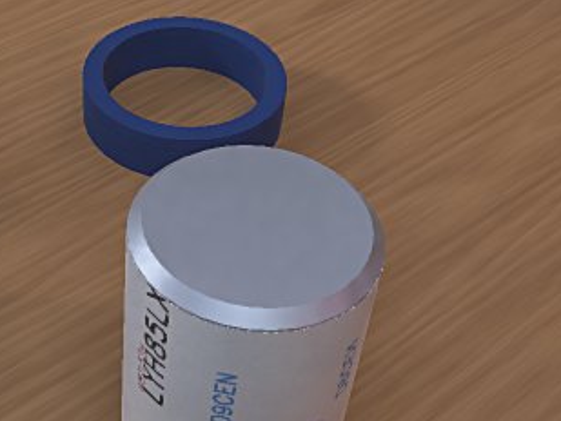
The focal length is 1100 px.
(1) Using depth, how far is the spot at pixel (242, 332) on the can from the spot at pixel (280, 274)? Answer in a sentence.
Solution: I'd say 2 centimetres.
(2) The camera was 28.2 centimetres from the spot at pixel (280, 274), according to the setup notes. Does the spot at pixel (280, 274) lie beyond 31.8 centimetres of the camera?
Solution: no
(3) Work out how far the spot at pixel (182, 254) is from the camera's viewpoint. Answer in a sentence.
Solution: The camera is 28.3 centimetres from the spot at pixel (182, 254).
